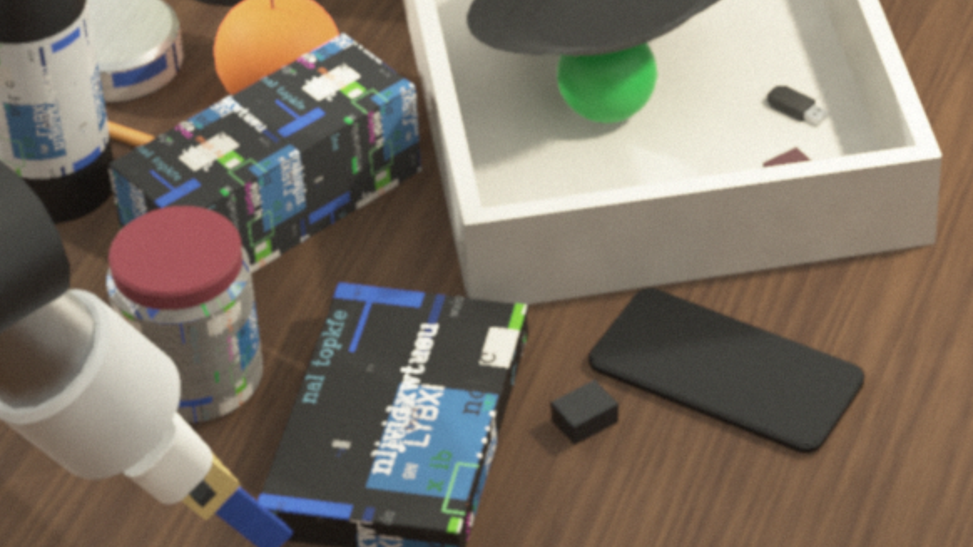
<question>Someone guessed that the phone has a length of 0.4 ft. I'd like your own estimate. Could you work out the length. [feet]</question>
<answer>0.5 ft.</answer>
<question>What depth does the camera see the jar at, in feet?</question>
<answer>5.6 ft.</answer>
